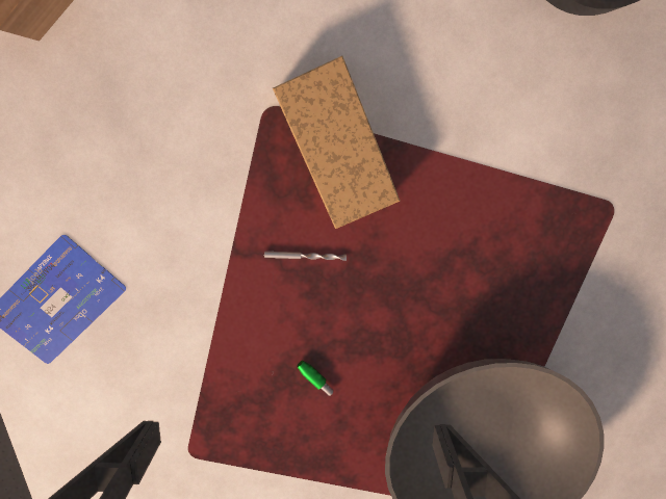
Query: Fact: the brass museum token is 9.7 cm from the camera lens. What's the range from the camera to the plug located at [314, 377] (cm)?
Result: About 32.1 cm from the camera.
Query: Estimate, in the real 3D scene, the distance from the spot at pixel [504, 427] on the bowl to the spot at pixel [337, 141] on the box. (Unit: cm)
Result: About 25.6 cm, straight-line.
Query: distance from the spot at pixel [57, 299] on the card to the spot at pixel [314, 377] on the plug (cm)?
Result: 18.6 cm or so.
